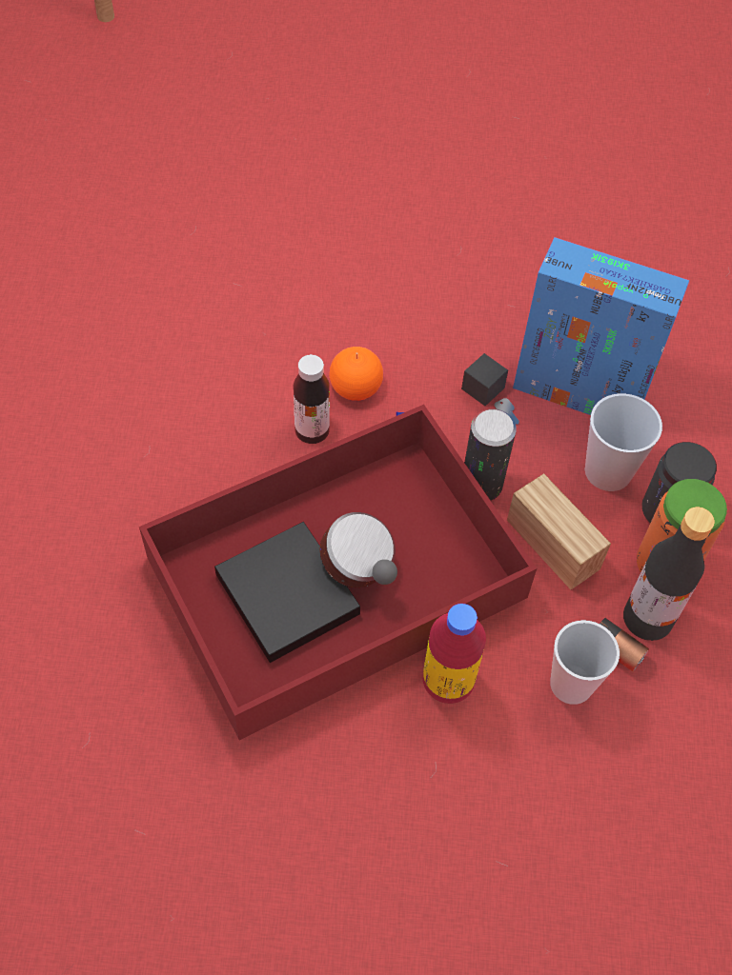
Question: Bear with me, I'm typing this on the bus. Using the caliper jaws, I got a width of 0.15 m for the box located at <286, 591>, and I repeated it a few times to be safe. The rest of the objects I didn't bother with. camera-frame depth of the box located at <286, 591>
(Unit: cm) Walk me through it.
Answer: Actual span ≈ 15.0 cm (given)
Opposite edges: (242, 617), (324, 568)
Span in pixels = √((324 - 242)² + (617 - 568)²) = 96 px
Focal length ≈ 1200 px
Distance = focal length · actual span / span in pixels = 1200 · 15.0 / 96 = 187.5 cm
